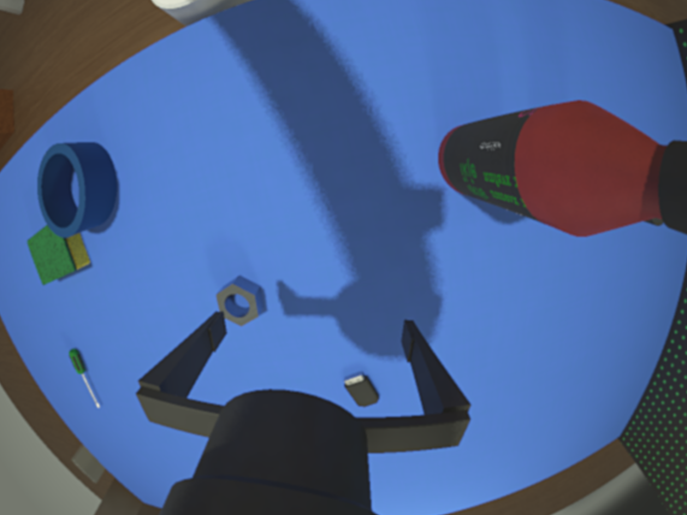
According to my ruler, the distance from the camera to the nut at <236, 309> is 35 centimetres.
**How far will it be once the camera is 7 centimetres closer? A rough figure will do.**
That would be 28 centimetres.

